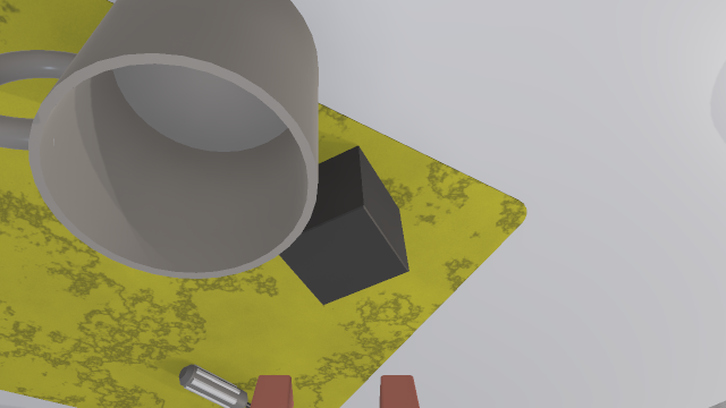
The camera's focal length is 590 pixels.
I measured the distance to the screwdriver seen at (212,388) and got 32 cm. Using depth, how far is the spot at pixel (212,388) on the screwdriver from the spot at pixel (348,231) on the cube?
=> 15.8 cm
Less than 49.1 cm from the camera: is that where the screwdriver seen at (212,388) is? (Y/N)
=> Y
